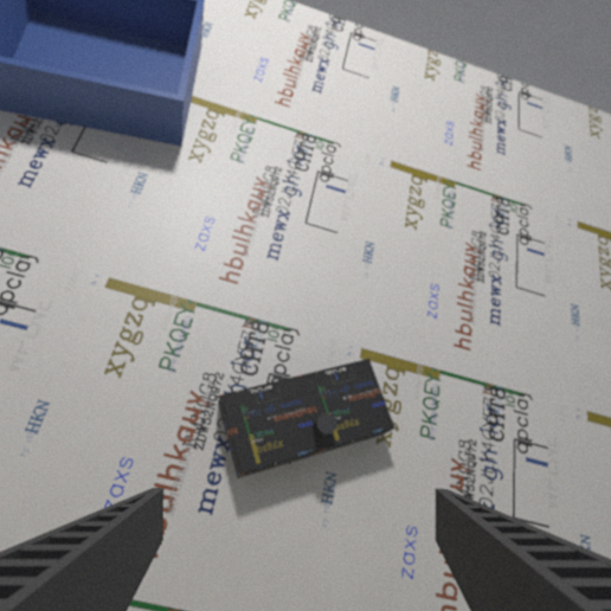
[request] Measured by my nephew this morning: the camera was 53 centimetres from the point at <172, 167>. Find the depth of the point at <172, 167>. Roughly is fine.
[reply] 53 centimetres
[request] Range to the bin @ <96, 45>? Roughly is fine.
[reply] 57 centimetres
